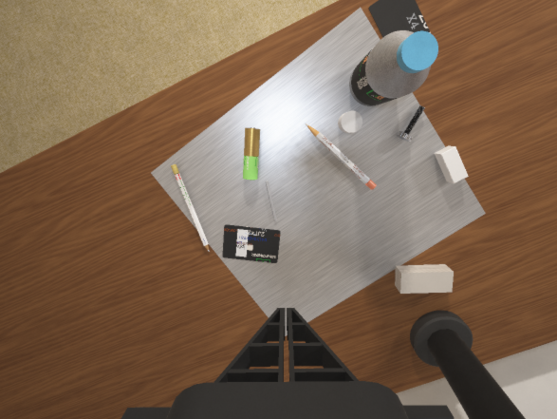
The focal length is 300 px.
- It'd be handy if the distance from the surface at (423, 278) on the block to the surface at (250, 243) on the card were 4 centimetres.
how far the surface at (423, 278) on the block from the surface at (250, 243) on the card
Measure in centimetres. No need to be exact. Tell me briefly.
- They're about 26 centimetres apart.
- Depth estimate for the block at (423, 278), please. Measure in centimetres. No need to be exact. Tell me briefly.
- 44 centimetres.
